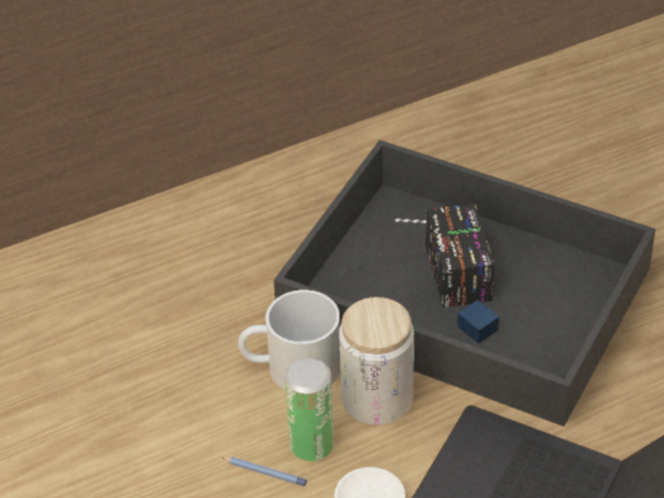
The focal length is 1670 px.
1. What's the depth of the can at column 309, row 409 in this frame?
1.93 m
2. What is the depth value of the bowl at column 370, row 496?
1.96 m
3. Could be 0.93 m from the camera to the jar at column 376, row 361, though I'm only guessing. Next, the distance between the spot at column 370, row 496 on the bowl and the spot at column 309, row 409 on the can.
0.13 m
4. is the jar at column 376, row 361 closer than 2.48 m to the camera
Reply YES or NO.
YES
